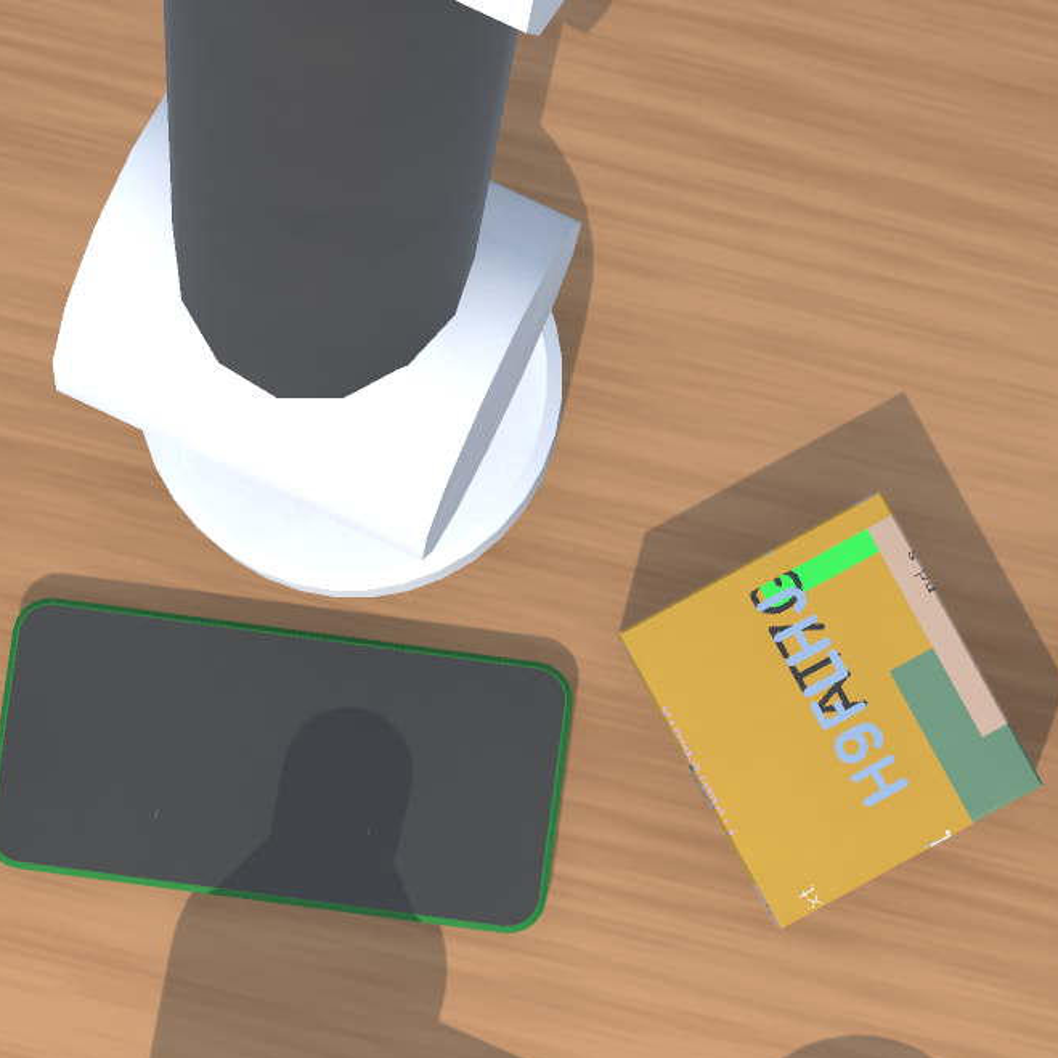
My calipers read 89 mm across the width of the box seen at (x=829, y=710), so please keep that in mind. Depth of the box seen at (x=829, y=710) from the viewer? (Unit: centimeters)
103.7 centimeters
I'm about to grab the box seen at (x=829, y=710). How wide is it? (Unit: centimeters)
8.9 centimeters
